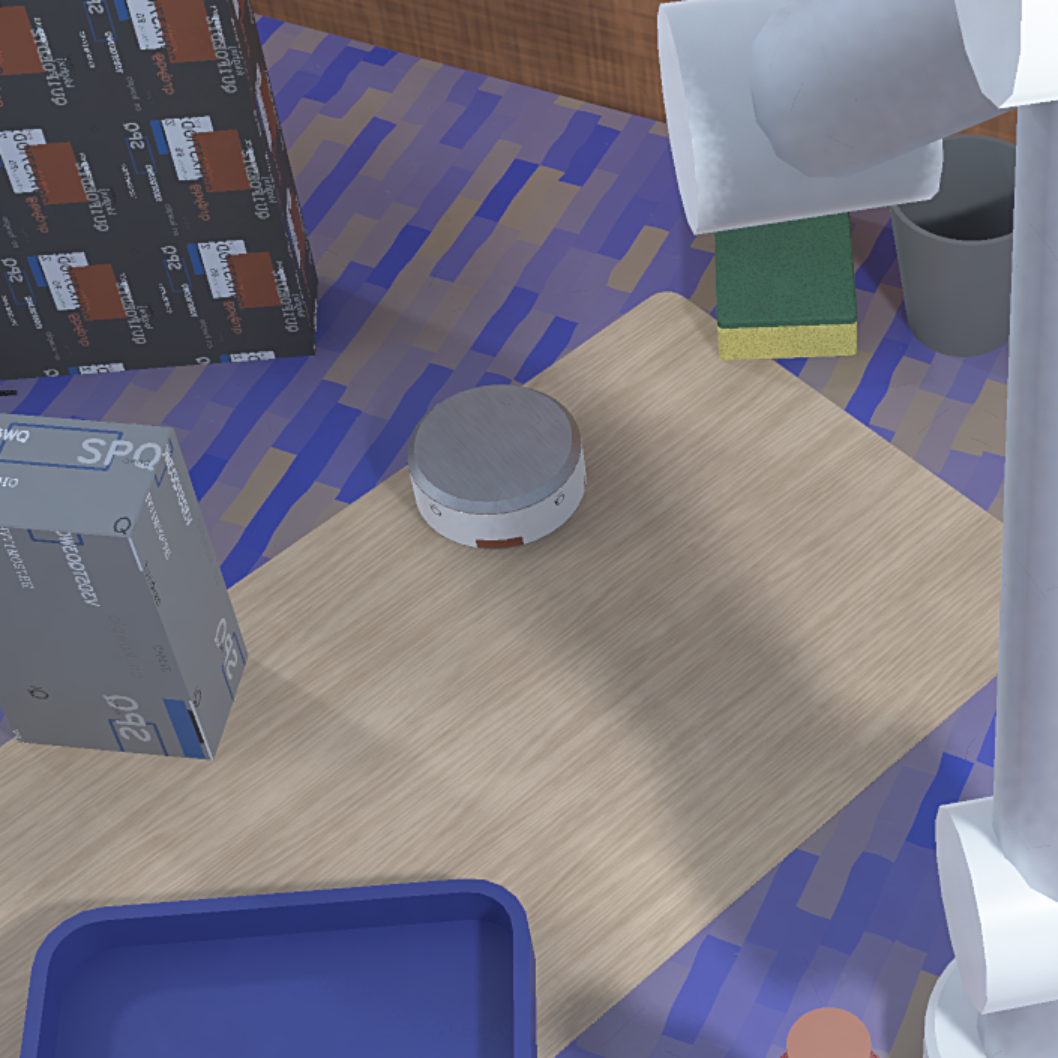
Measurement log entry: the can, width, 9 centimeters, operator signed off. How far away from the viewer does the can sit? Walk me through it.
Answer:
True span ≈ 9.0 cm (from the question)
Edge pixels: (413, 483), (581, 450)
Apparent span = √((581 - 413)² + (483 - 450)²) = 171 px
Focal length ≈ 2350 px
Depth = focal length · true span / apparent span = 2350 · 9.0 / 171 = 123.7 cm
